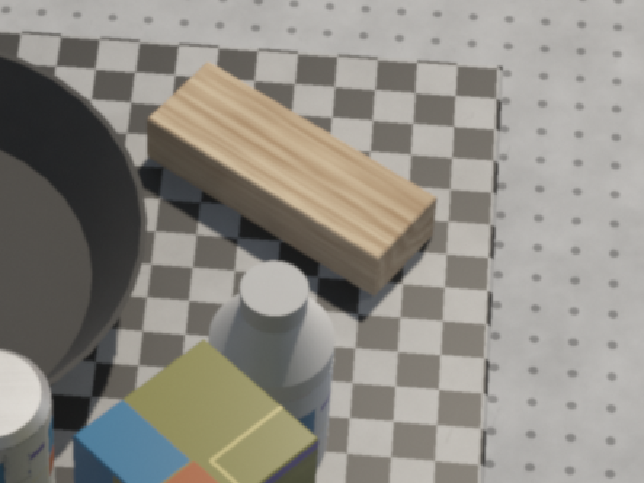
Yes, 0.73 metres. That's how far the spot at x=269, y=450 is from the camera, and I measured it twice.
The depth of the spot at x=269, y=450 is 0.73 metres.
